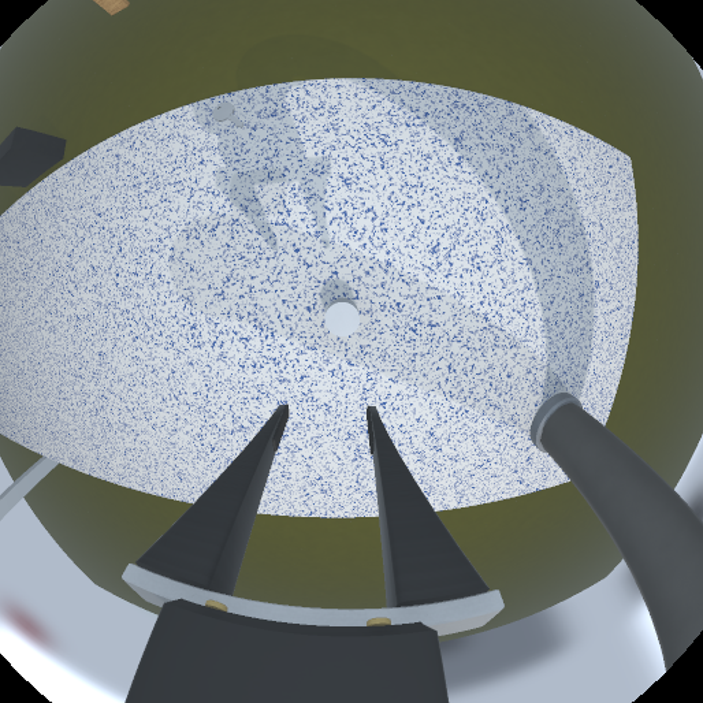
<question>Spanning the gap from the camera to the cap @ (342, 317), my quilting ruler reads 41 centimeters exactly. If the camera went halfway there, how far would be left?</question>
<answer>20.5 centimeters.</answer>
